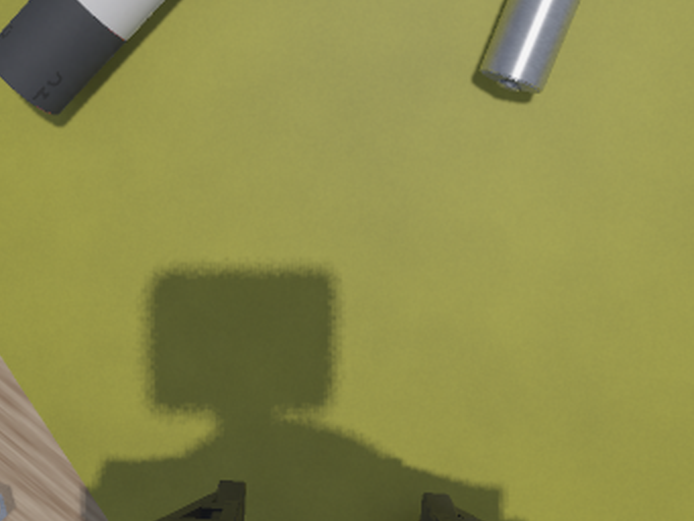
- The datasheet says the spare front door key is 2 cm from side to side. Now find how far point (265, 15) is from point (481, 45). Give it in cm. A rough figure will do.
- 5 cm
